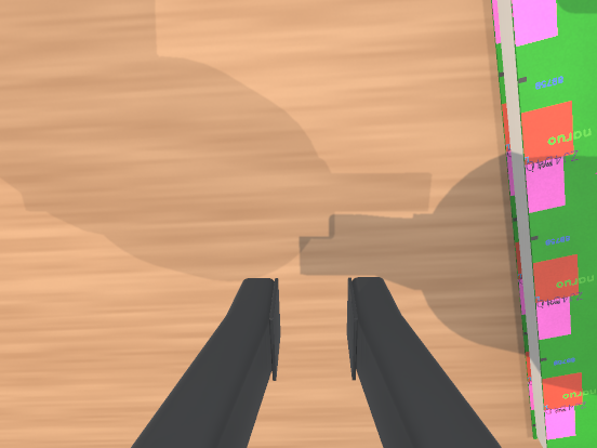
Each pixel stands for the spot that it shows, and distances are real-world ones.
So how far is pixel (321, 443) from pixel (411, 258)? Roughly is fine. Roughly 11 cm in a straight line.
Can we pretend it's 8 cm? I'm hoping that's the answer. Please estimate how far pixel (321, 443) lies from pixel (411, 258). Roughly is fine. It's about 11 cm.
